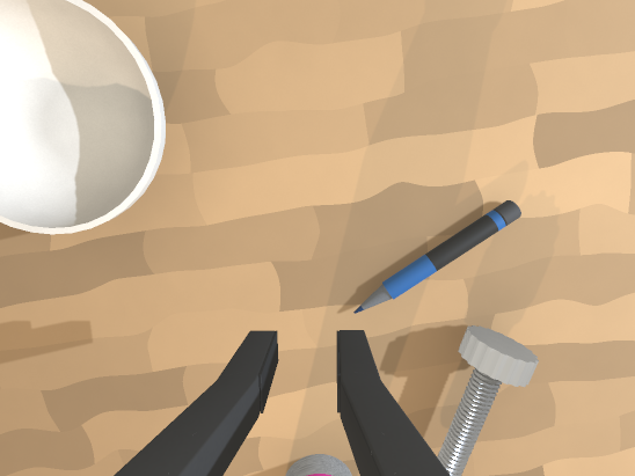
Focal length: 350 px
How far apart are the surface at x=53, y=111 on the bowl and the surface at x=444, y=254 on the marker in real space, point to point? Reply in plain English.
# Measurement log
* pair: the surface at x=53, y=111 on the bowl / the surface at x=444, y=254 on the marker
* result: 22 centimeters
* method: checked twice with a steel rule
The distance from the surface at x=53, y=111 on the bowl to the surface at x=444, y=254 on the marker is 22 centimeters.
